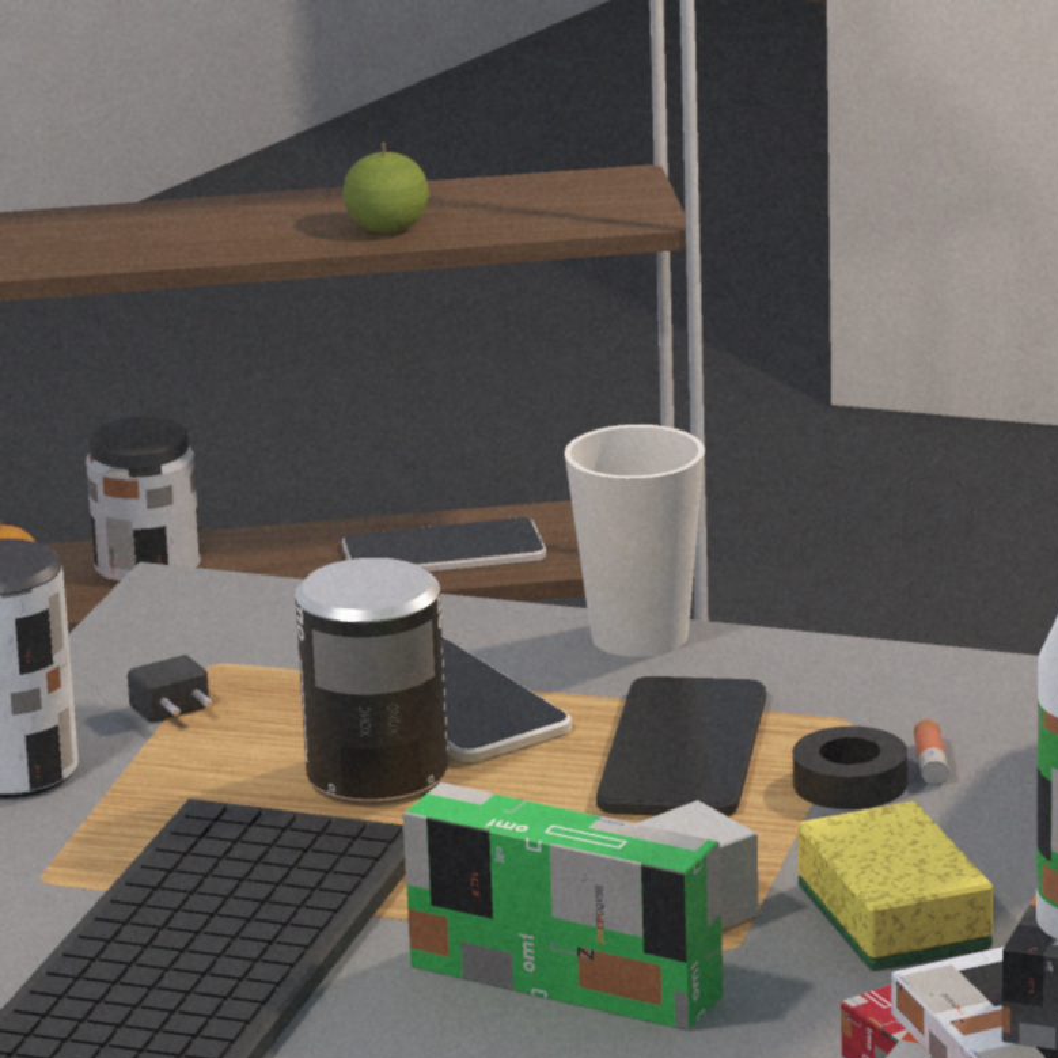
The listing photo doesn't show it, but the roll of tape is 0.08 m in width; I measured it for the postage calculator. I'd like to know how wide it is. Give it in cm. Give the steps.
Real span ~ 8.0 cm (your figure)
So the width is 8.0 cm.
